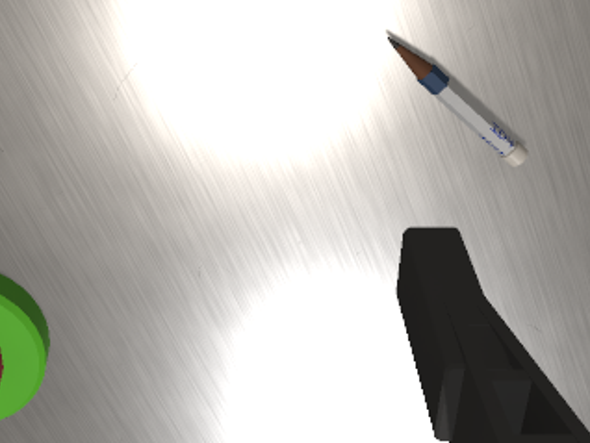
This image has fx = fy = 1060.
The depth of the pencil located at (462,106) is 0.48 m.
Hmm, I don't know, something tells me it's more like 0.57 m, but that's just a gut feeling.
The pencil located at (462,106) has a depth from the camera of 0.48 m.
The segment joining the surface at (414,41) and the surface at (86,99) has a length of 0.15 m.
